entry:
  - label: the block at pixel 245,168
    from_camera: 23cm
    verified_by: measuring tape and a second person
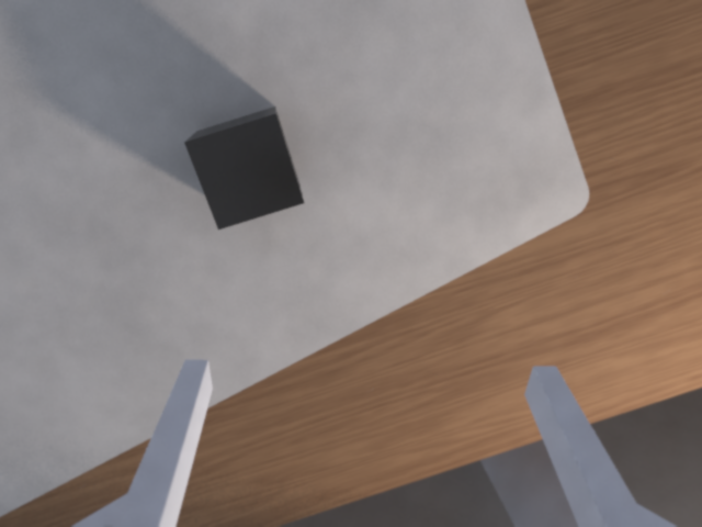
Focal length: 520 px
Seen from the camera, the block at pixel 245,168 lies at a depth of 23cm.
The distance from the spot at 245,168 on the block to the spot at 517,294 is 19cm.
